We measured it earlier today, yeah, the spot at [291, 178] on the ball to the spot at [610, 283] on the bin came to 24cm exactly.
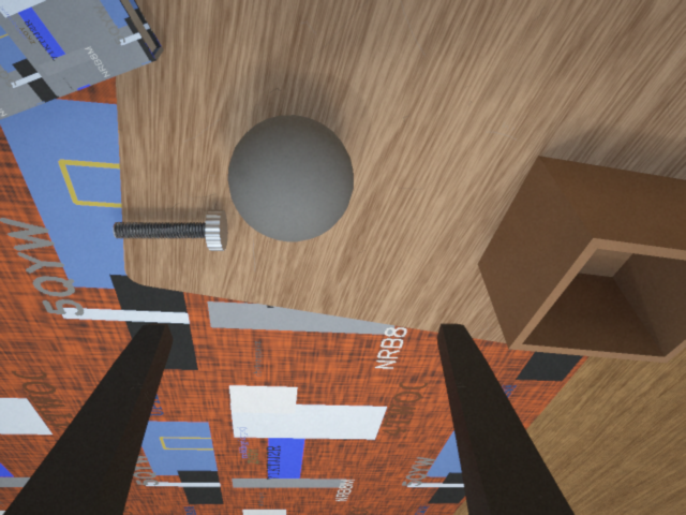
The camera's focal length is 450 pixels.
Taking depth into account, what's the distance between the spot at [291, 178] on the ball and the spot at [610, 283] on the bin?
The stated value is 24cm.
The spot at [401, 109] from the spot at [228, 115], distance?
Straight line: 8.5cm.
